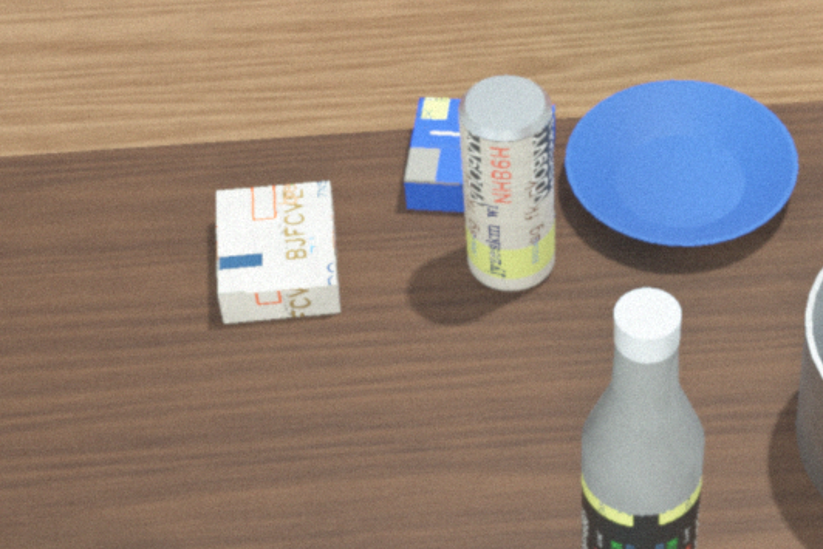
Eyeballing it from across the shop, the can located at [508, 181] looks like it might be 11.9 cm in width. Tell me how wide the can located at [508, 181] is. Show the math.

Depth: about 117.0 cm
Edge pixels: (462, 185), (552, 181)
Span in the image = sqrt((552 - 462)^2 + (185 - 181)^2) = 90 px
Focal length: about 2030 px
Physical span = depth * span in the image / focal length = 117.0 * 90 / 2030 = 5.2 cm
